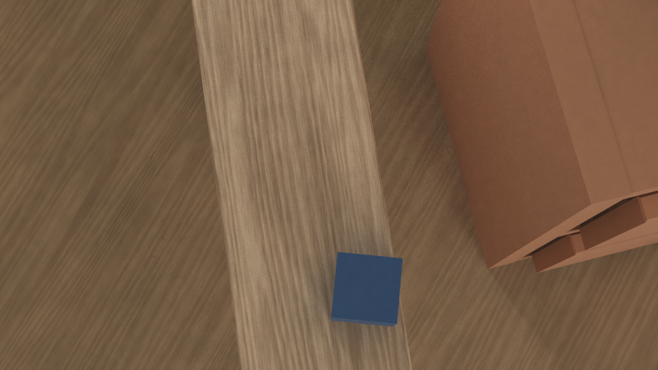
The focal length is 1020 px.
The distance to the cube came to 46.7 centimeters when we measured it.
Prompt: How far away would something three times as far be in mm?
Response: 1401 mm

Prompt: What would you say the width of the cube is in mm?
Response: approximately 30 mm

